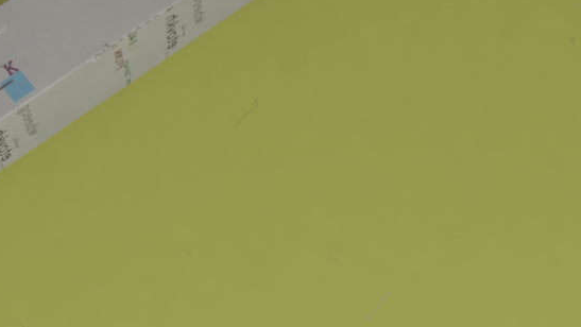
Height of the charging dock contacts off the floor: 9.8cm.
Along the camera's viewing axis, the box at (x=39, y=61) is 50.5cm out.
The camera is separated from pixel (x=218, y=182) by 53cm.
